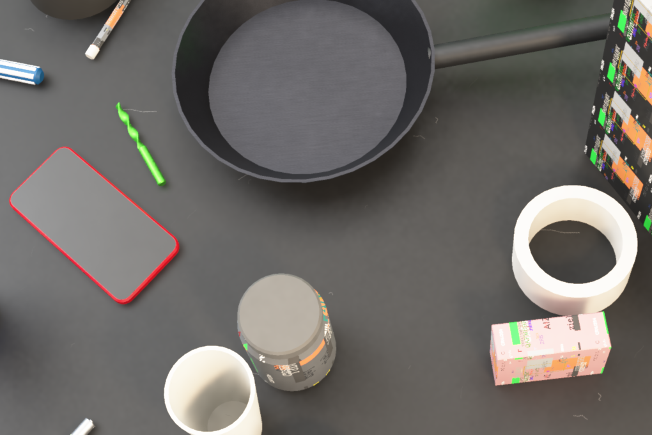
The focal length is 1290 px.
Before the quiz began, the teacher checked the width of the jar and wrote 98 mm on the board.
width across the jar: 98 mm
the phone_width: 107 mm
